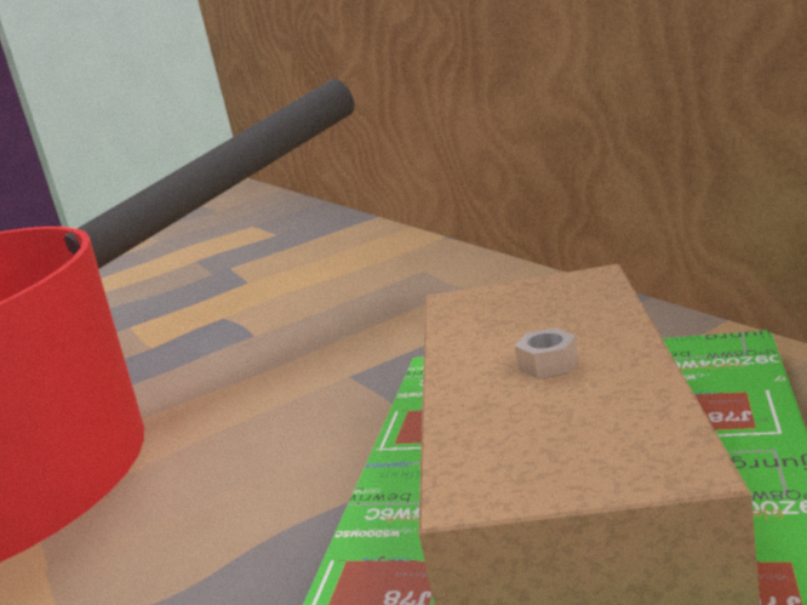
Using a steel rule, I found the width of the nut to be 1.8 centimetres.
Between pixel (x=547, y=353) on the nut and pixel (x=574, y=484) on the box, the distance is 5.8 centimetres.
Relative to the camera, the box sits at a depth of 21.6 centimetres.
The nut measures 1.8 centimetres across.
